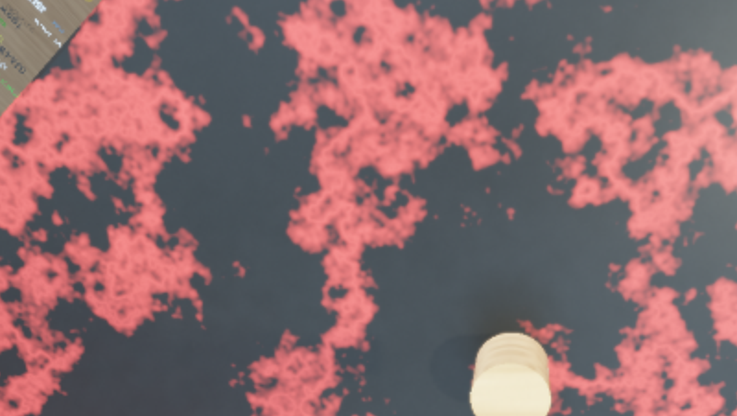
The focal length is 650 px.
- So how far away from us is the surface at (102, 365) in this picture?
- 241mm
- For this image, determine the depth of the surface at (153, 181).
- 220mm
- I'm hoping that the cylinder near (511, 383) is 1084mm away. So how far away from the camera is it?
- 184mm
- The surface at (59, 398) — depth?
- 248mm
